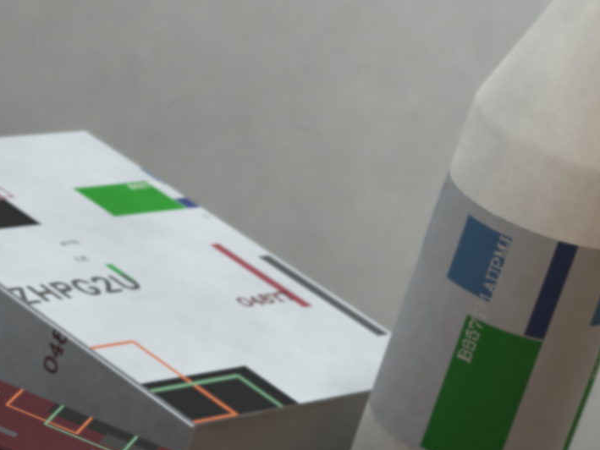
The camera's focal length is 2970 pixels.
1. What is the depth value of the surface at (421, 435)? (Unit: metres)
approx. 0.842 m
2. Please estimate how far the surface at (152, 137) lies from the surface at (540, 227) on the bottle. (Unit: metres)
approx. 0.501 m
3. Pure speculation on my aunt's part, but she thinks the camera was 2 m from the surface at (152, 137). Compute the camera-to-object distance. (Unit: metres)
approx. 1.296 m
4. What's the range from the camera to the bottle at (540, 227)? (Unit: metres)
approx. 0.815 m
